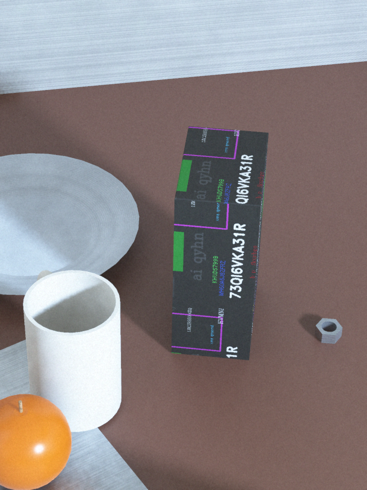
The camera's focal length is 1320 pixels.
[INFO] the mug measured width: 70 mm.
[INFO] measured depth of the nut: 1098 mm.
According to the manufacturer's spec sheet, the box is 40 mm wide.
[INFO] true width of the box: 40 mm.
